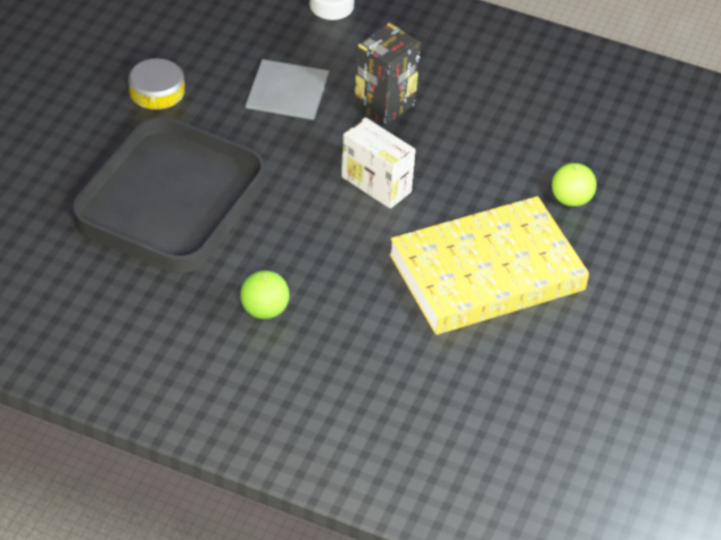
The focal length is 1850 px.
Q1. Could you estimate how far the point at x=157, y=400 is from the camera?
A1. Around 2.48 m.

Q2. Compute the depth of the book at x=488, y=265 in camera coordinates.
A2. 2.62 m from the camera.

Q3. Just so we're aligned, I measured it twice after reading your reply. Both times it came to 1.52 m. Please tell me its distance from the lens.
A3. The depth is 1.52 m.

